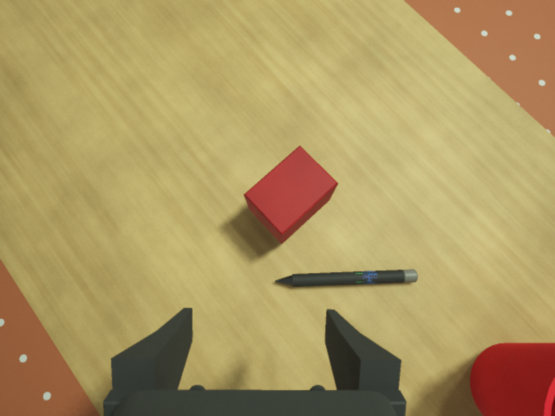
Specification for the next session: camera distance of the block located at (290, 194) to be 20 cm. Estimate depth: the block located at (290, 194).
about 22.4 cm
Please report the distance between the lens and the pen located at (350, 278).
about 24.8 cm
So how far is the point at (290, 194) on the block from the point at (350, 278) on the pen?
about 7.7 cm
